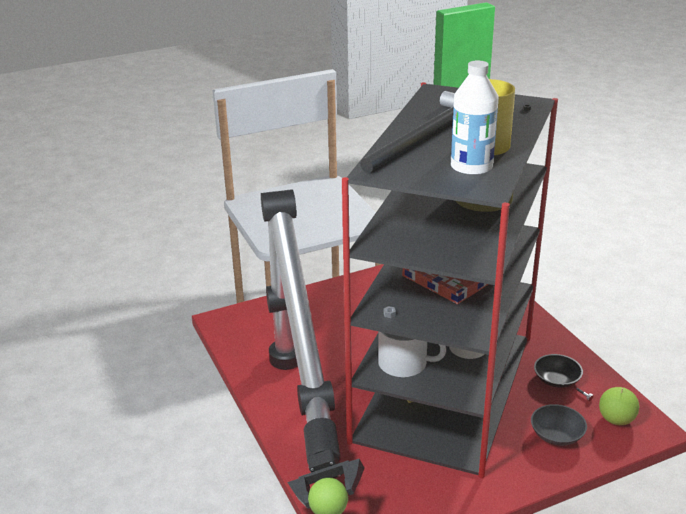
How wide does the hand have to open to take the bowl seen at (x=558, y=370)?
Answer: 0.1 meters.
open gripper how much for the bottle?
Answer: 0.06 meters.
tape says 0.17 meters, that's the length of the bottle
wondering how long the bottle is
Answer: 0.17 meters.
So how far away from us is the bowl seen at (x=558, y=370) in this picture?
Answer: 1.81 meters.
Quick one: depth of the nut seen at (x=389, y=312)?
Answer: 1.51 meters.
